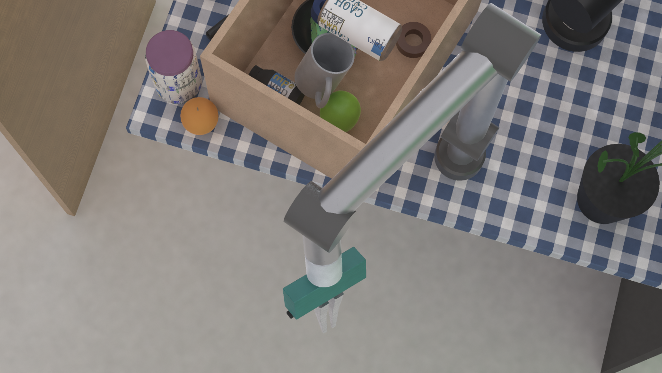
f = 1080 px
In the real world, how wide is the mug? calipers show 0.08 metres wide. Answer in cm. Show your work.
Real size: about 8.0 cm (your figure)
No estimate is needed, so the answer is 8.0 cm.
